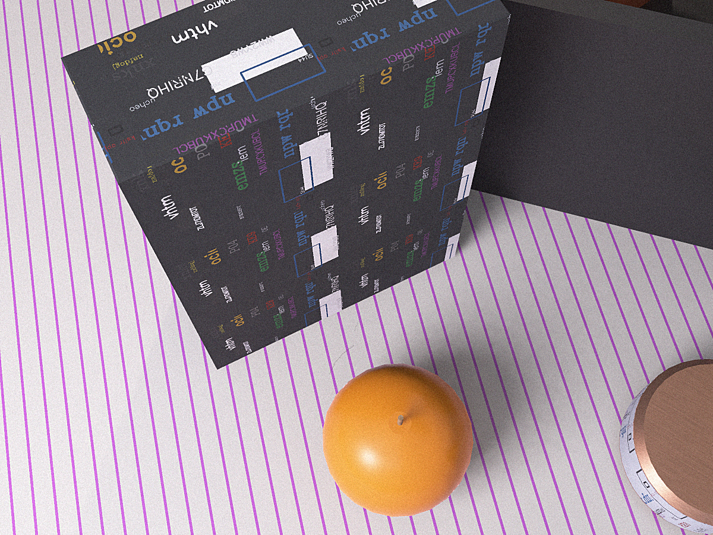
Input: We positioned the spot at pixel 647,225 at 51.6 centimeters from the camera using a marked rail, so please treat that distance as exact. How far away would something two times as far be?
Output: 103.2 centimeters
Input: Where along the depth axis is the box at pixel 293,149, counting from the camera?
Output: approximately 32.8 centimeters
